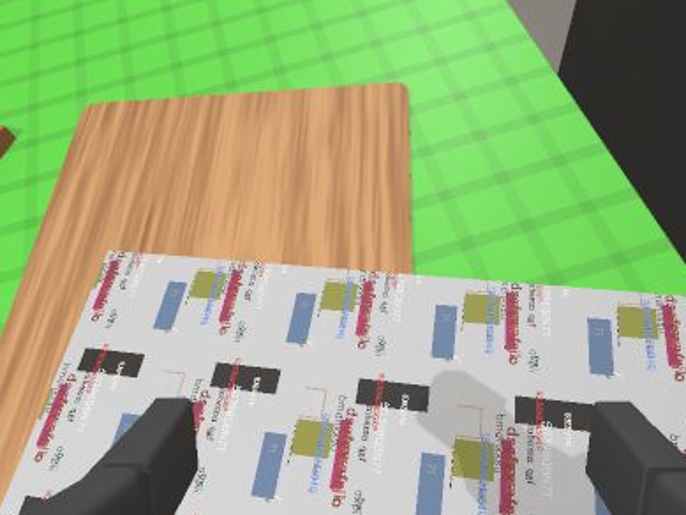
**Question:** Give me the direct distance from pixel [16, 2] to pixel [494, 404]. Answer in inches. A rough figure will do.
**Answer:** roughly 18 in

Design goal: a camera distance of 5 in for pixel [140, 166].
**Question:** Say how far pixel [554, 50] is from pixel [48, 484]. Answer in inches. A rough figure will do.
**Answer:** That's roughly 49 in.

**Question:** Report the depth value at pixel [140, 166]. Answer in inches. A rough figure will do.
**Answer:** It's about 13 in away.

